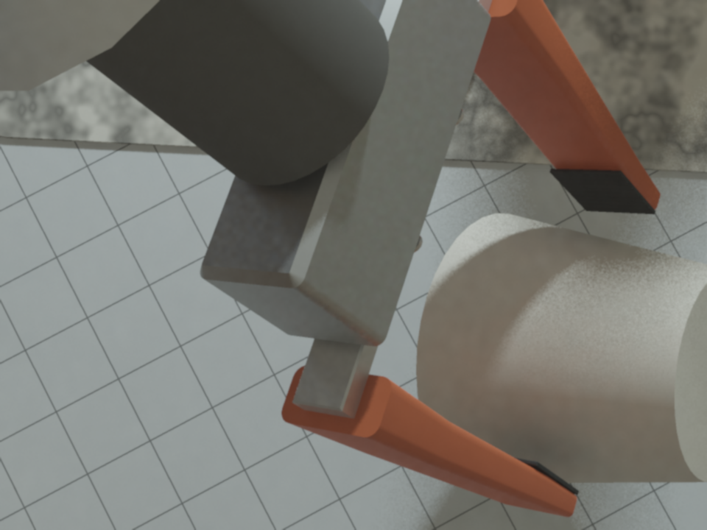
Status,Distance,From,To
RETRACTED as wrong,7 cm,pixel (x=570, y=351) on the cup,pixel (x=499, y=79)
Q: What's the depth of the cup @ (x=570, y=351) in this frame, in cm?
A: about 38.7 cm
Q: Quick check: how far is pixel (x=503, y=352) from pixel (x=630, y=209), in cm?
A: about 6.3 cm
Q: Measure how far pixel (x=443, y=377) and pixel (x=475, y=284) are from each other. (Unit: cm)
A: about 2.9 cm
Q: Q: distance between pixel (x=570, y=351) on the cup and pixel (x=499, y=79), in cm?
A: about 7.9 cm
